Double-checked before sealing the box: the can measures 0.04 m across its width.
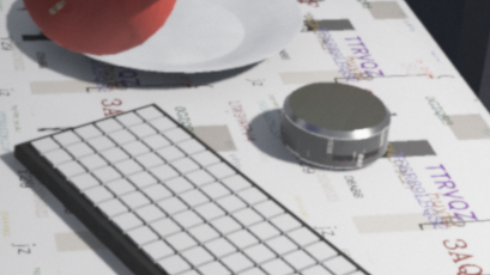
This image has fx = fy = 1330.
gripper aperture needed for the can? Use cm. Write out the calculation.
Actual size ≈ 4.0 cm, as given
Answer: 4.0 cm
